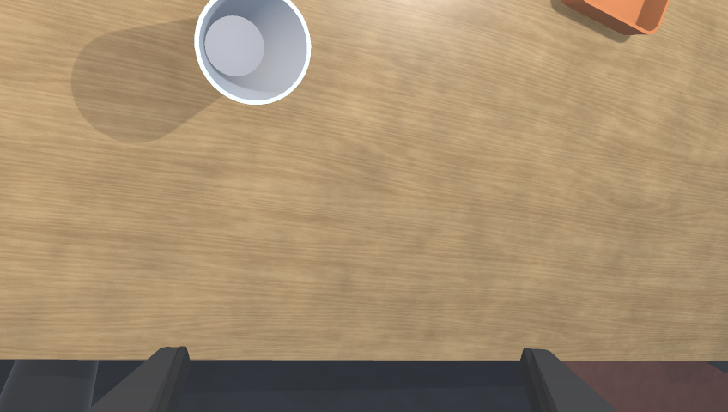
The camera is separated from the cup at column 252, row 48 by 46 centimeters.
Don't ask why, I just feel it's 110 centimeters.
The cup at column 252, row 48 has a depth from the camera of 46 centimeters.
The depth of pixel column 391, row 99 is 52 centimeters.
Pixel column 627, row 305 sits 72 centimeters from the camera.
